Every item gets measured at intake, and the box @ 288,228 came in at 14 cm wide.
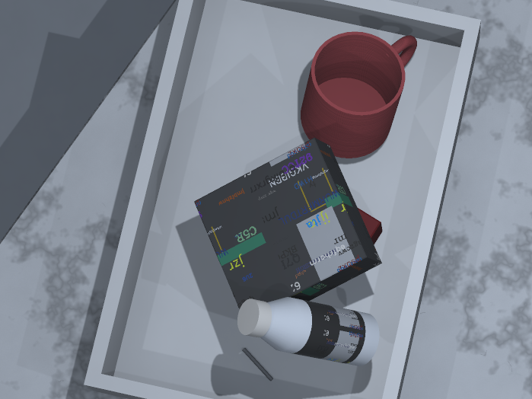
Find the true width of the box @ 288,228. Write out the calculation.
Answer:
Real size: about 14.0 cm (your figure)
So the width is 14.0 cm.
